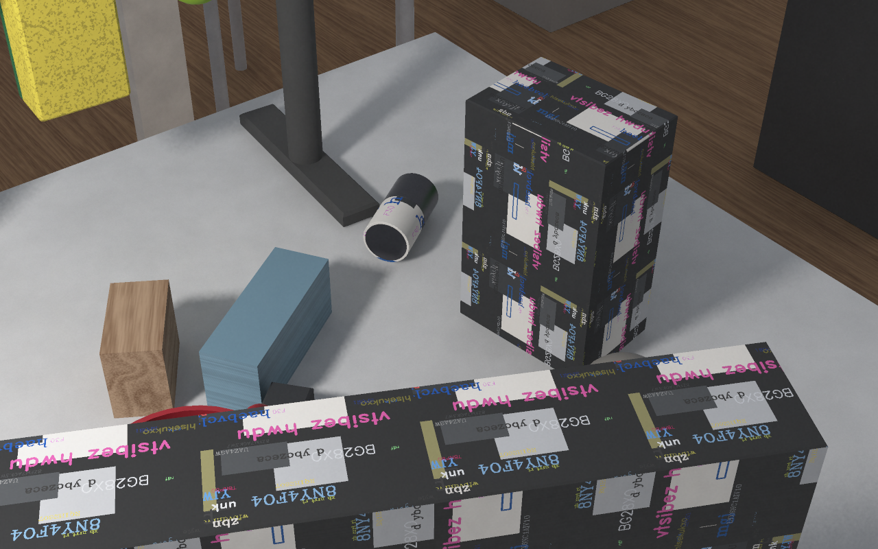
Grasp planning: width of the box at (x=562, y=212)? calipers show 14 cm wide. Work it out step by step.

Real span = 14.0 cm (given)
Answer: 14.0 cm
